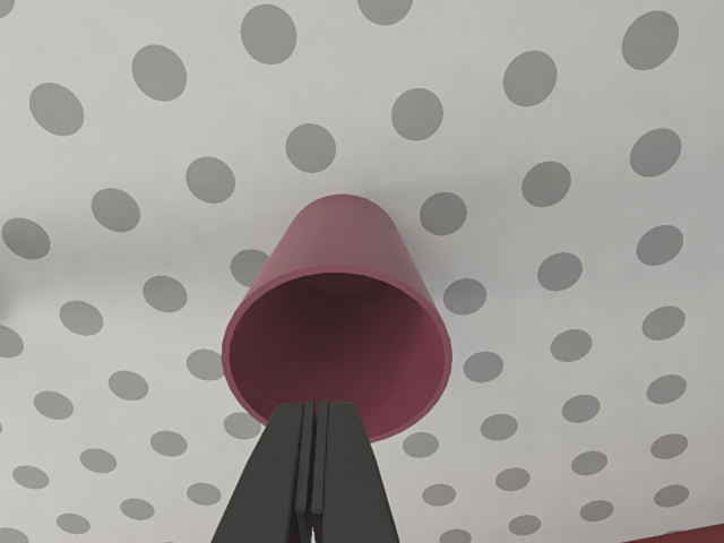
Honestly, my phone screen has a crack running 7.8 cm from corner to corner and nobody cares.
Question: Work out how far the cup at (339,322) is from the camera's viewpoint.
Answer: 29.1 cm

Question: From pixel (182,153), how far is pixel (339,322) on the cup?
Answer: 11.9 cm

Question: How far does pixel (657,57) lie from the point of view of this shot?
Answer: 25.1 cm

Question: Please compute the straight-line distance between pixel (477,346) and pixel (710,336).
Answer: 14.3 cm

